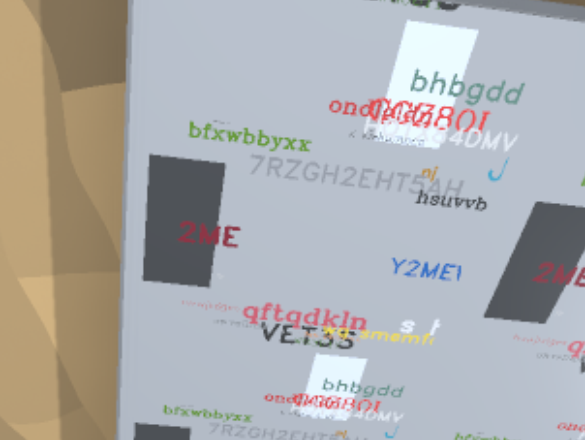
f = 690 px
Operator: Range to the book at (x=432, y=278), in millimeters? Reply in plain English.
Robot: That's 153 mm.
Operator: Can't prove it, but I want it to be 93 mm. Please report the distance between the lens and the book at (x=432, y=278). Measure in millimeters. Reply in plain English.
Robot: About 153 mm from the camera.
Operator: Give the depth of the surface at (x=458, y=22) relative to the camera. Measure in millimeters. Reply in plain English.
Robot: Estimated at 125 mm.
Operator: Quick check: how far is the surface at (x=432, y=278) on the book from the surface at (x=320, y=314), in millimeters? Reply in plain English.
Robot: I get 26 mm.
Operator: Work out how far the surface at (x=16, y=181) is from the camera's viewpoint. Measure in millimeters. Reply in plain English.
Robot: Looks like 148 mm.
